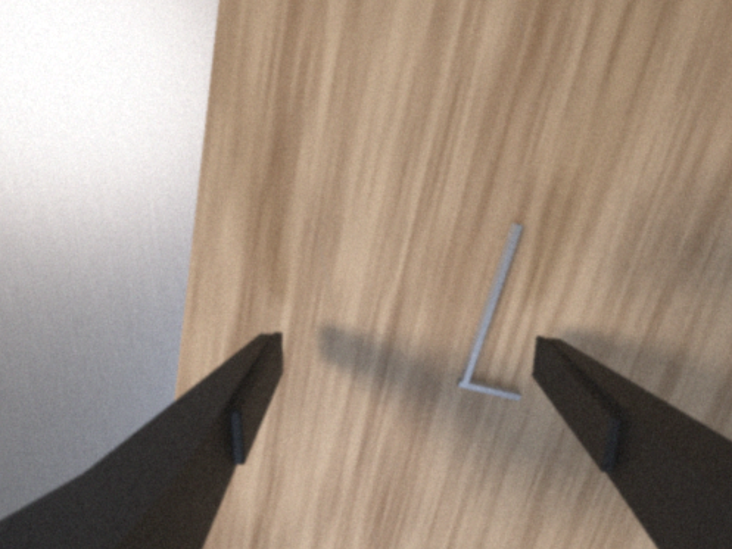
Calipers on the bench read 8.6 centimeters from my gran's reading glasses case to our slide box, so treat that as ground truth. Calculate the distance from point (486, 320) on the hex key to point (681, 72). Around 8.4 centimeters.
